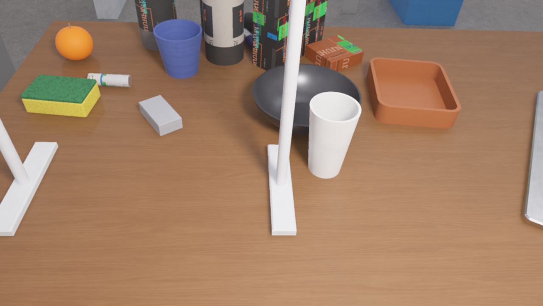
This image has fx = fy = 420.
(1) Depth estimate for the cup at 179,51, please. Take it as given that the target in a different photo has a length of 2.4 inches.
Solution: 28 inches
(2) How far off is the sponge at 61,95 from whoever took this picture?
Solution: 26 inches
